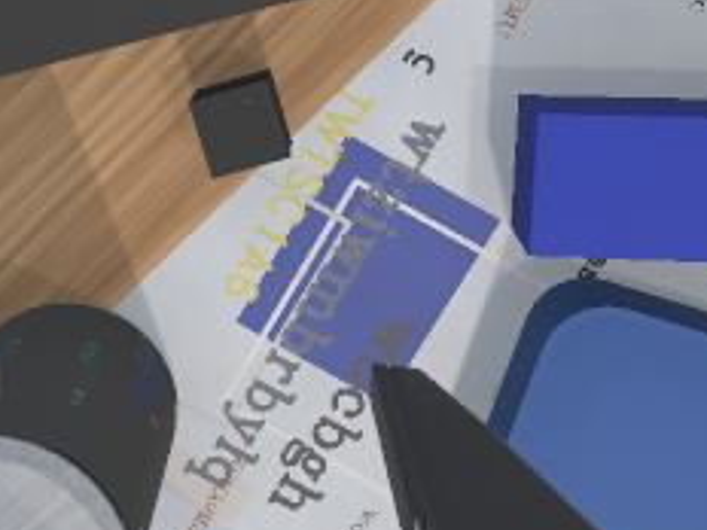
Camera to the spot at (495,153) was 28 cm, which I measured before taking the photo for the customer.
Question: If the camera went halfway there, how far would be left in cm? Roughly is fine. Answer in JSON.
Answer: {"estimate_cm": 14}

